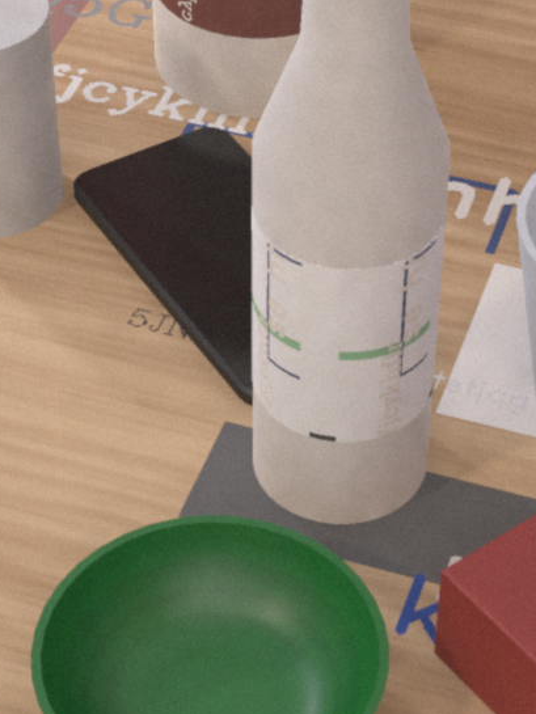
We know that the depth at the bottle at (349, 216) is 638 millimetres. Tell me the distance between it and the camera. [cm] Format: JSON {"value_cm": 63.8}
